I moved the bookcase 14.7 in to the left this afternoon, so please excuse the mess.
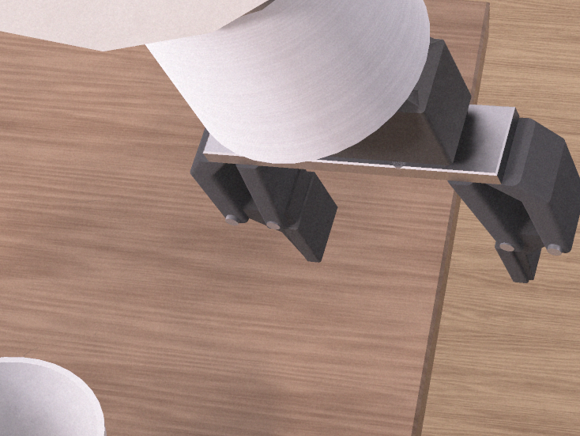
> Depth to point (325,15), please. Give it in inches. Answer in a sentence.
Point (325,15) is at a depth of 18 in.
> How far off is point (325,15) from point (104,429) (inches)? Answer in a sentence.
As the crow flies, point (104,429) to point (325,15) is 14.1 in.
